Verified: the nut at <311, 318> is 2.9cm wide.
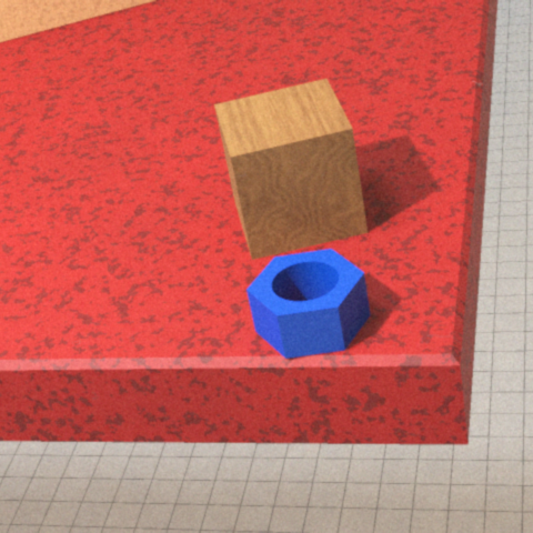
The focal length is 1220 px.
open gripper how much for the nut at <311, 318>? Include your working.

Physical span = 2.9 cm, as given
So the width is 2.9 cm.
